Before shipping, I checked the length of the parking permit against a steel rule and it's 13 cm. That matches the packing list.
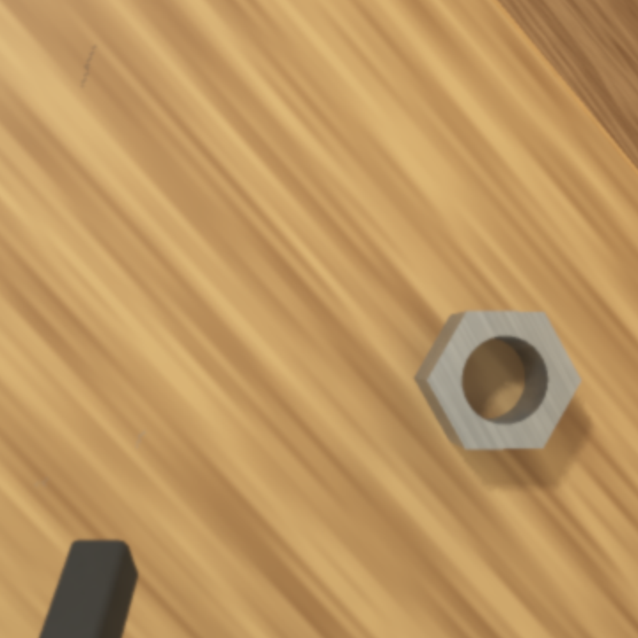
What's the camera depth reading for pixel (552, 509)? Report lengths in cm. about 16.7 cm
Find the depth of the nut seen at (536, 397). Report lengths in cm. about 15.8 cm
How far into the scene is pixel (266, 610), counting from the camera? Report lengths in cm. about 16.2 cm
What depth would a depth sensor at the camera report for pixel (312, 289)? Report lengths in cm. about 16.5 cm
